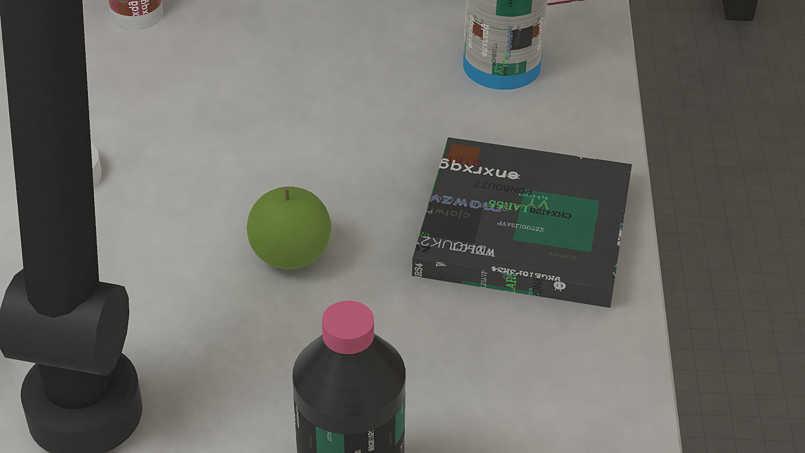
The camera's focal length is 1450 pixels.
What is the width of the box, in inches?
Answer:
approximately 5.8 in
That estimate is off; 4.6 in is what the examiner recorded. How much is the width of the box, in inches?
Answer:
4.6 in
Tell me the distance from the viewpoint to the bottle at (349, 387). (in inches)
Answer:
approximately 26.4 in
